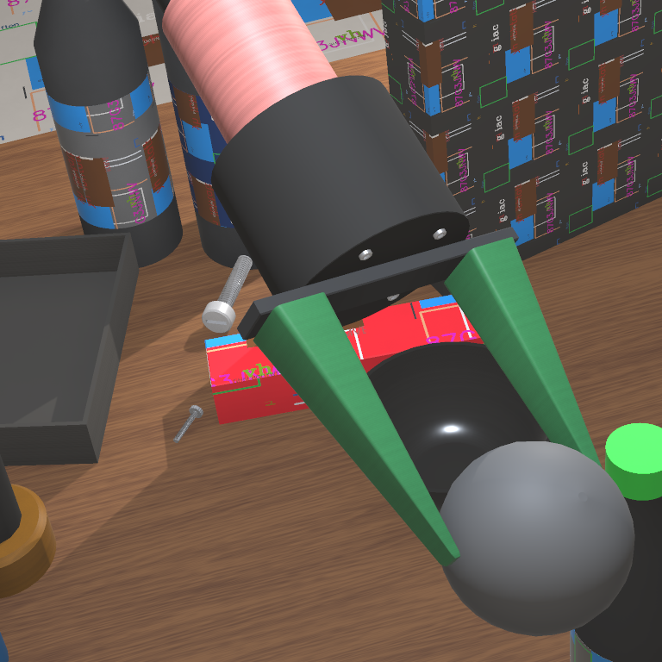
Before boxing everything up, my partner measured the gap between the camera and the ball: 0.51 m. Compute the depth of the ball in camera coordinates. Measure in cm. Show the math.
Distance from the camera = 51.0 cm (given)
There's nothing to calculate: the depth is 51.0 cm.
